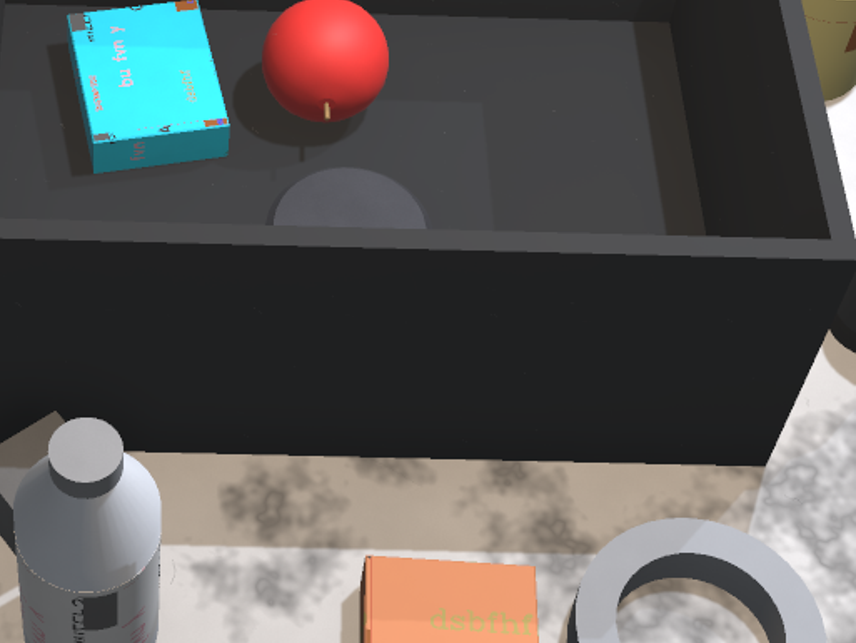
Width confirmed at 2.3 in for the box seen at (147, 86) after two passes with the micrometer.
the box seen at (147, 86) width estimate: 2.3 in.
